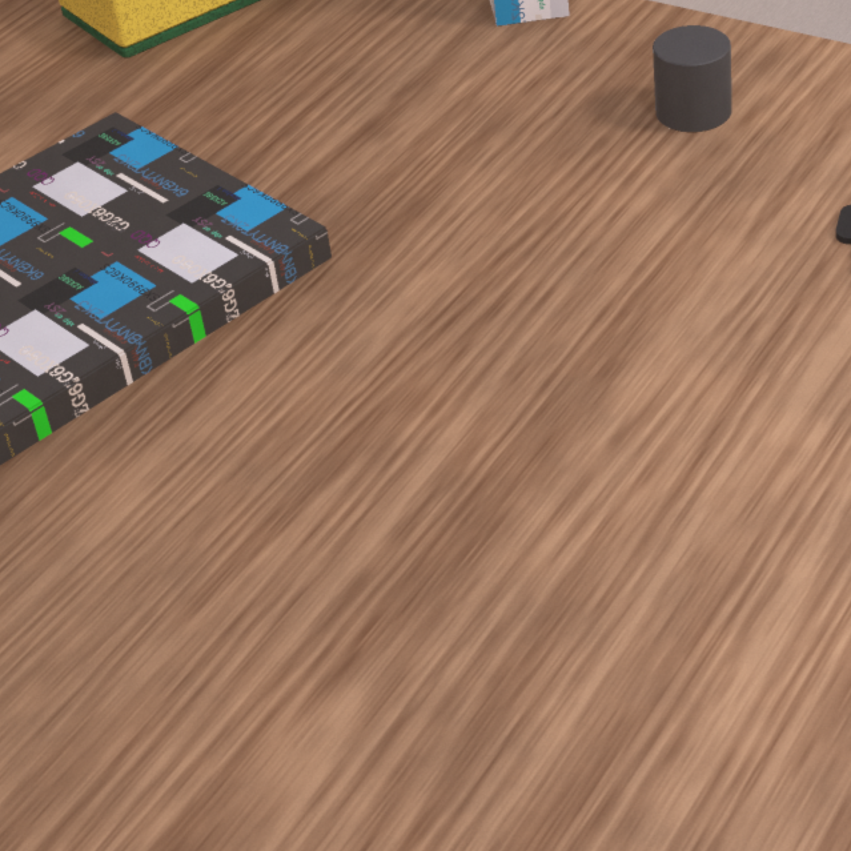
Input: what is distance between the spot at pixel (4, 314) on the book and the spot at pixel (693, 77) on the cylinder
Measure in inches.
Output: about 13.6 inches
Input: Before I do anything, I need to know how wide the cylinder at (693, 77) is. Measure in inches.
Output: about 1.5 inches
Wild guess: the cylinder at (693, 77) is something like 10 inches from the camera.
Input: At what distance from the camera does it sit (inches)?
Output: about 39 inches
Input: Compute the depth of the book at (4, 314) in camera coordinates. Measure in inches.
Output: about 35.3 inches
